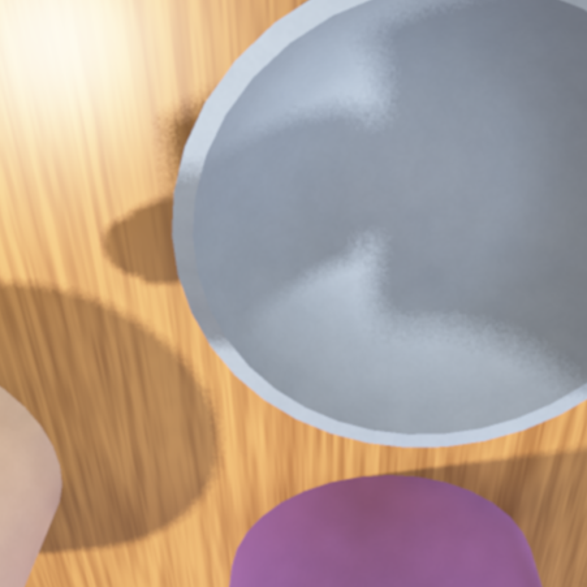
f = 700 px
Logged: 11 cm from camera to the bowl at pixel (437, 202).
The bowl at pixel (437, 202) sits 11 cm from the camera.
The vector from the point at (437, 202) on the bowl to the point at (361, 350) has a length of 2.8 cm.
